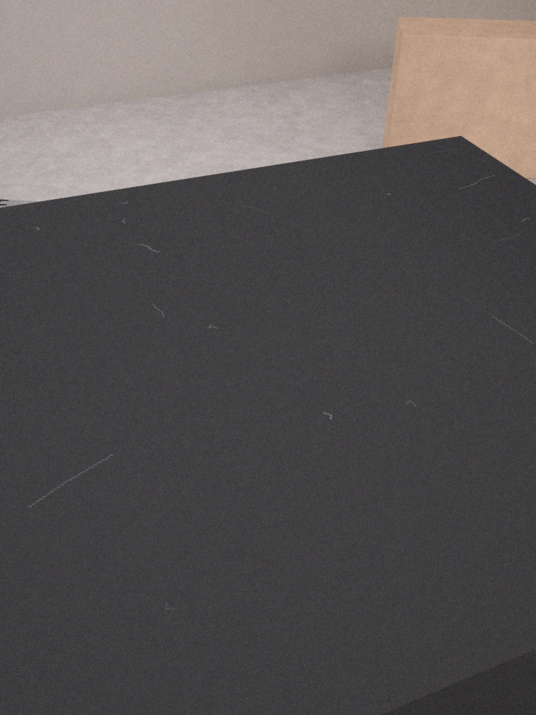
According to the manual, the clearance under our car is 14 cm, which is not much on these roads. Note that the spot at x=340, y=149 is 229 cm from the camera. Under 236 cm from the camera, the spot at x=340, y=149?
Yep.
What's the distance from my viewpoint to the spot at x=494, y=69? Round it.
About 191 cm.
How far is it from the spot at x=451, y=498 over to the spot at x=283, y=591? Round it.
About 4 cm.
